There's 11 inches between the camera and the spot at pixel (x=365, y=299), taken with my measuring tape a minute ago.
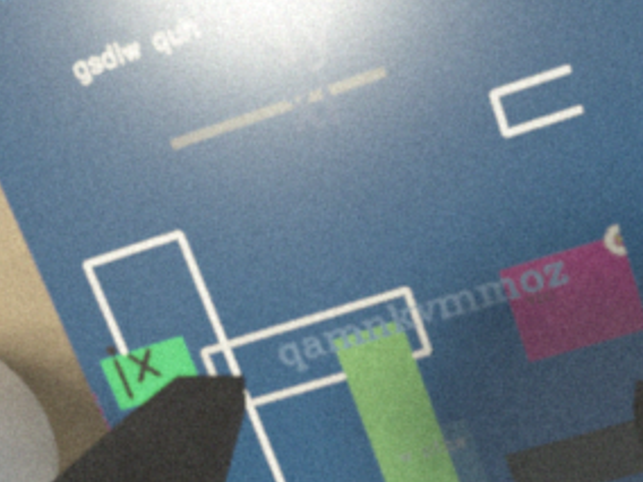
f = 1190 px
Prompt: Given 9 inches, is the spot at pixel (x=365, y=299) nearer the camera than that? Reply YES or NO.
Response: NO.

